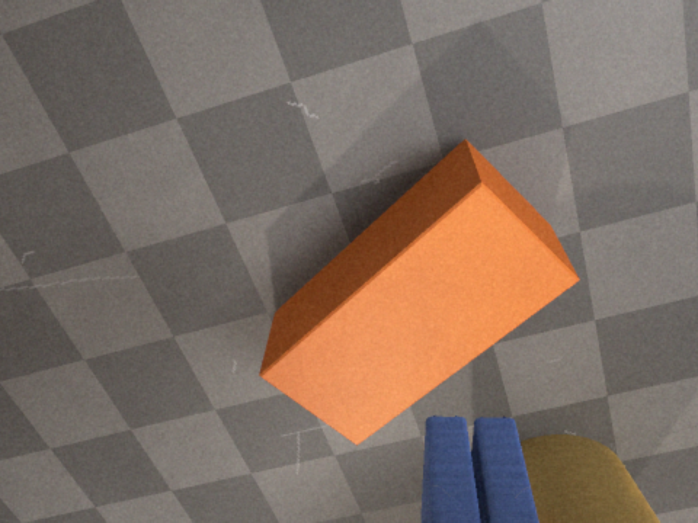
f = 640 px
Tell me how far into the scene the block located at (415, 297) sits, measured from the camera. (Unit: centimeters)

14.2 centimetres

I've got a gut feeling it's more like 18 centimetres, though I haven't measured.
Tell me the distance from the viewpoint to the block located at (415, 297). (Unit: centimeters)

14.2 centimetres

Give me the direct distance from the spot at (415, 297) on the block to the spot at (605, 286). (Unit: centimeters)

6.2 centimetres

